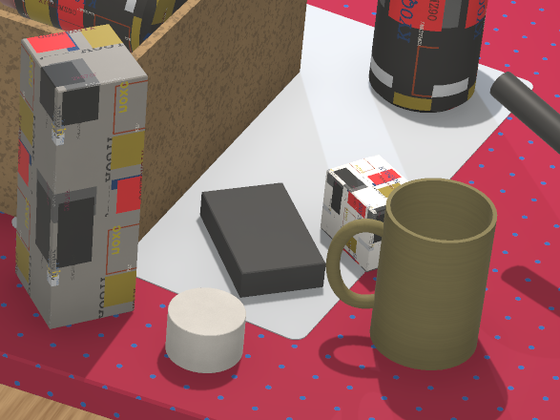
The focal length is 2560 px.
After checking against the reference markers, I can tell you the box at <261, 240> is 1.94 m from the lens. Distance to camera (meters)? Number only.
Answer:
1.94
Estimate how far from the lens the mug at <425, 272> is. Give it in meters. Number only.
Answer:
1.82
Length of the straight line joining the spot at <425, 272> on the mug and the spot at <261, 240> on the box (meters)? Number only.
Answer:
0.17
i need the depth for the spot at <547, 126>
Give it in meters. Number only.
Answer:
1.9
